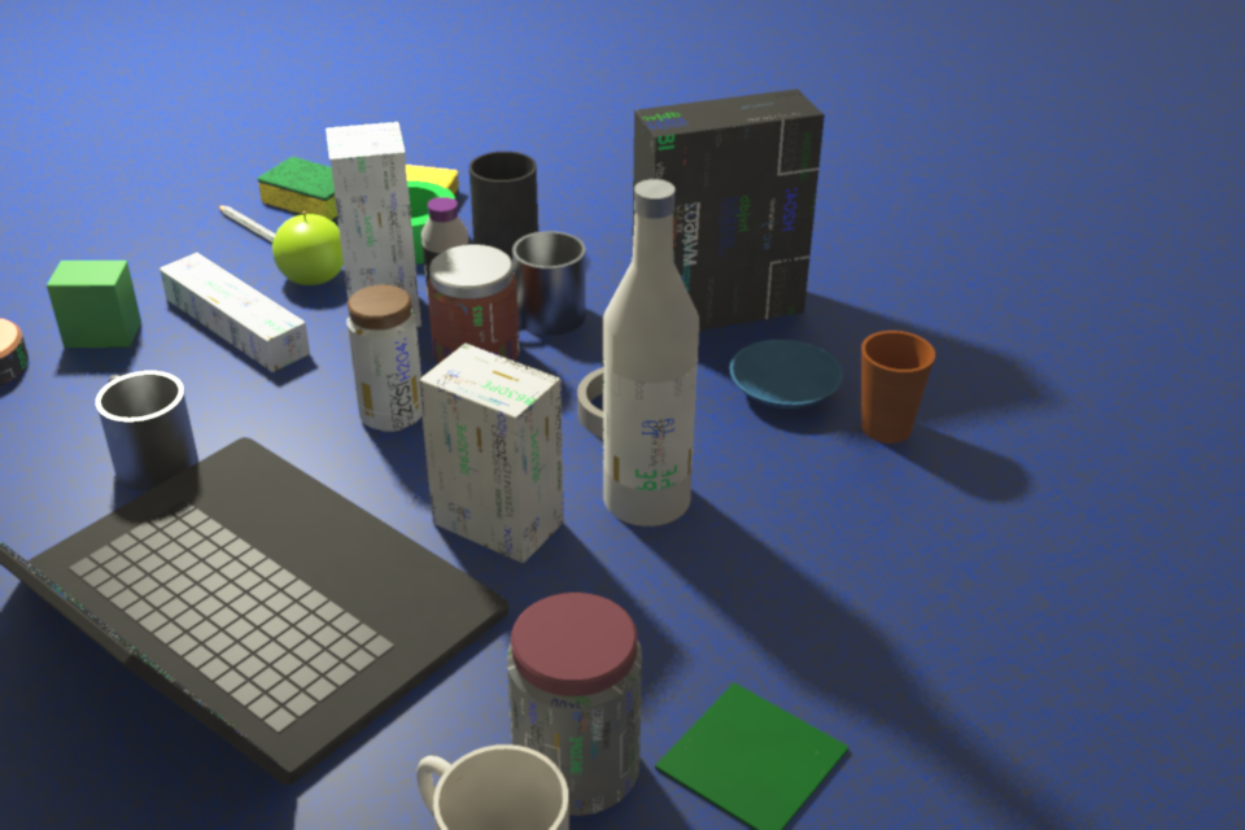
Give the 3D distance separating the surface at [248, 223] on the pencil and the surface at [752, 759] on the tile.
91.7 centimetres
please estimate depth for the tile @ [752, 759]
98.8 centimetres
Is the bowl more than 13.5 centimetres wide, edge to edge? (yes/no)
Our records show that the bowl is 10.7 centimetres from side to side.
No
